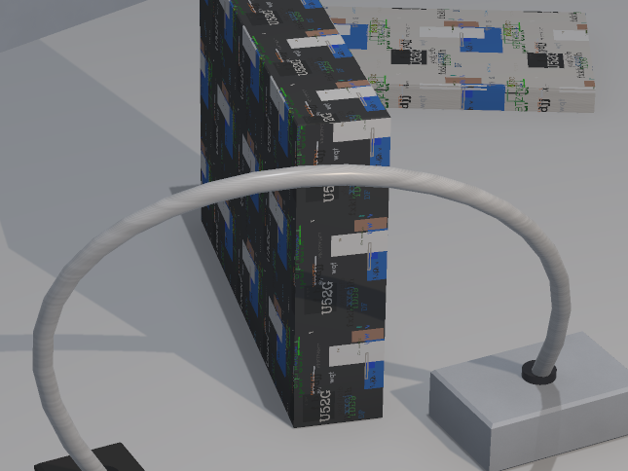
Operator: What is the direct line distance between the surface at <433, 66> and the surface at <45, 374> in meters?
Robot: 0.66 meters
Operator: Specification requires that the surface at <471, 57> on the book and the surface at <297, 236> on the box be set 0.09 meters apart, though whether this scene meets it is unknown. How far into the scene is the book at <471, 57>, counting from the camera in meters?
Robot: 2.05 meters
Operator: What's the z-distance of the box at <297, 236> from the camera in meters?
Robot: 1.58 meters
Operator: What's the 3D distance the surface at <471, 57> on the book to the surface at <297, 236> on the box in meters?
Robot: 0.51 meters
